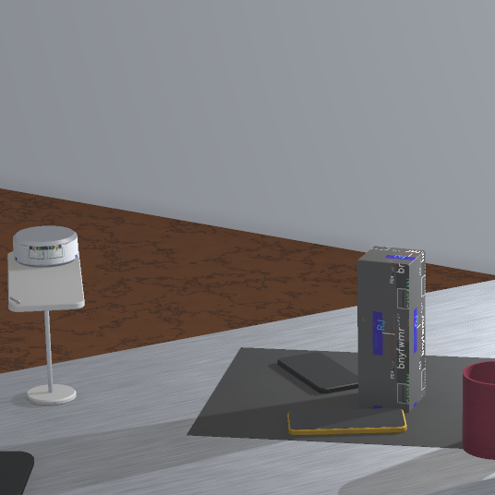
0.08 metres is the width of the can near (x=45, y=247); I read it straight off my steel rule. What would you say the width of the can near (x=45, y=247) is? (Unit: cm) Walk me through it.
Physical size = 8.0 cm (as stated)
Answer: 8.0 cm
